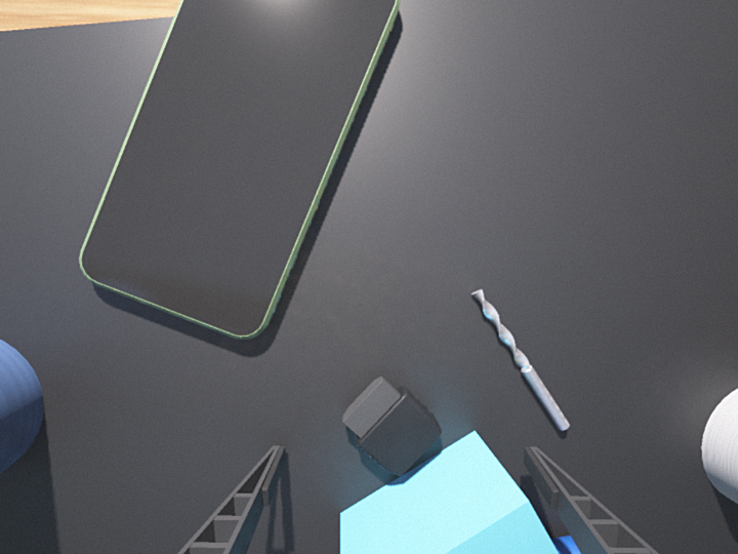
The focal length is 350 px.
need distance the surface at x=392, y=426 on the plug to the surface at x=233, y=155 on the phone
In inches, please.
4.9 inches
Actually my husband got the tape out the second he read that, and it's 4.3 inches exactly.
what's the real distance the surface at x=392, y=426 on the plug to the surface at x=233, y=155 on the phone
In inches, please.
4.3 inches
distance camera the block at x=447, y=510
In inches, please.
4.3 inches
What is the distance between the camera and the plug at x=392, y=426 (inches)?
4.9 inches
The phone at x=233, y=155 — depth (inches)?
4.6 inches
